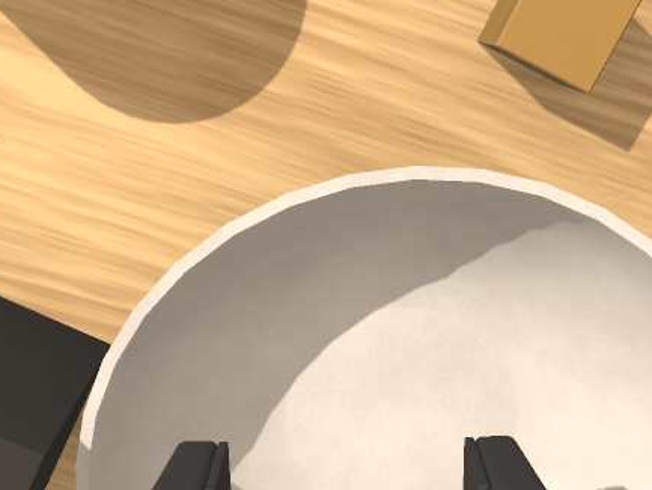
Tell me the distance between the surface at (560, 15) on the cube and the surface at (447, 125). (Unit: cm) 4.5cm
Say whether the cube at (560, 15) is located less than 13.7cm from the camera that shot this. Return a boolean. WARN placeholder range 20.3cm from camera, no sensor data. False
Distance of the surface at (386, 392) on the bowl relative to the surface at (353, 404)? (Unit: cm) 1.1cm
